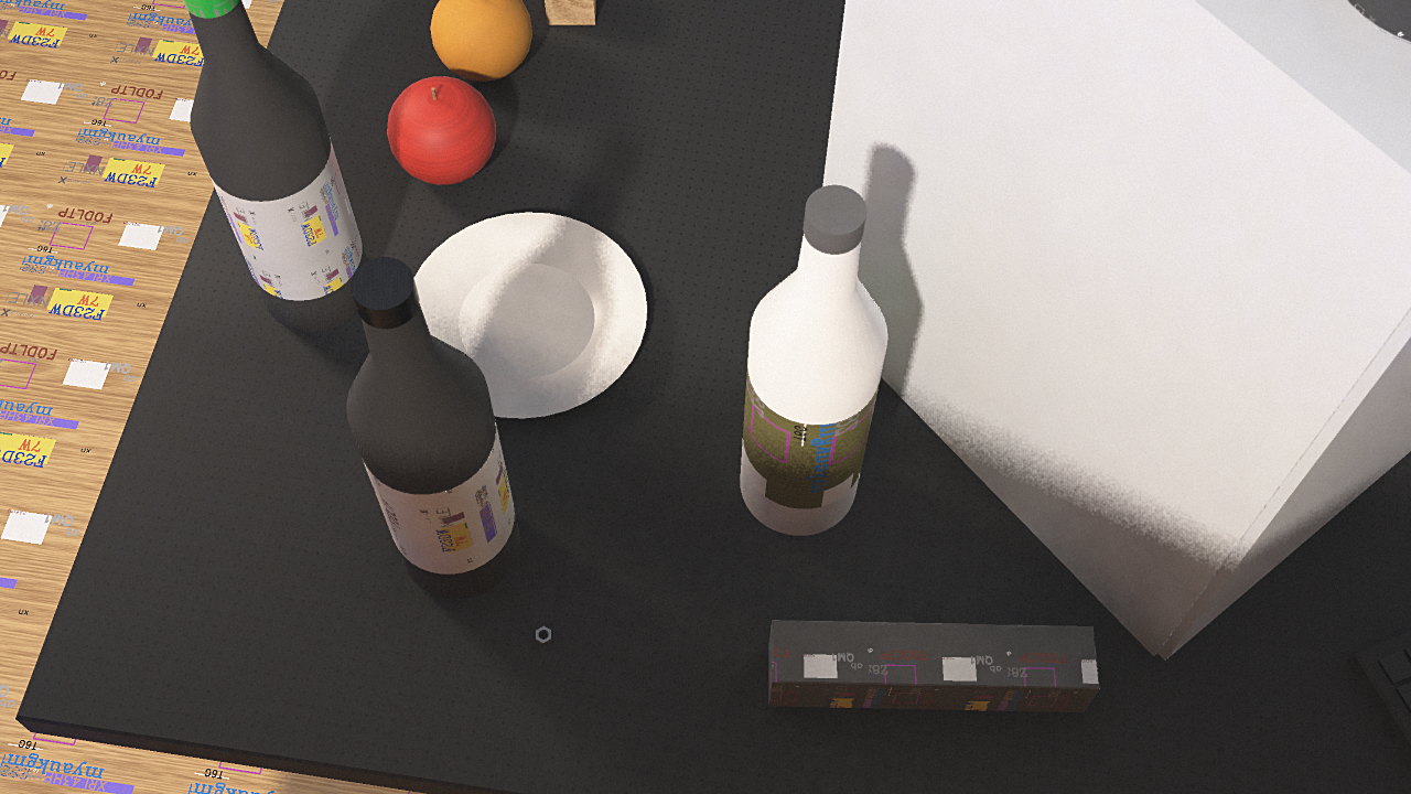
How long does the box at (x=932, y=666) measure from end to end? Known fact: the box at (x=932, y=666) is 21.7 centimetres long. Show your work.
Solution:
Real size ≈ 21.7 cm, as given
So the length is 21.7 cm.
